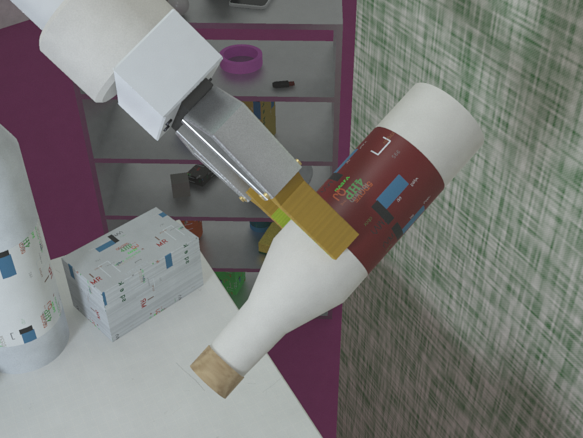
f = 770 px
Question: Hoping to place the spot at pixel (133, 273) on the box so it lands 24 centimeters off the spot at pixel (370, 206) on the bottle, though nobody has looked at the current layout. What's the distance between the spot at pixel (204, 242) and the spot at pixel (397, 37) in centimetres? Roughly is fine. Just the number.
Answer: 119

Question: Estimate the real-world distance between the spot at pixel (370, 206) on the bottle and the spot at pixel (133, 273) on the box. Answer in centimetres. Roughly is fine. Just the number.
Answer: 38

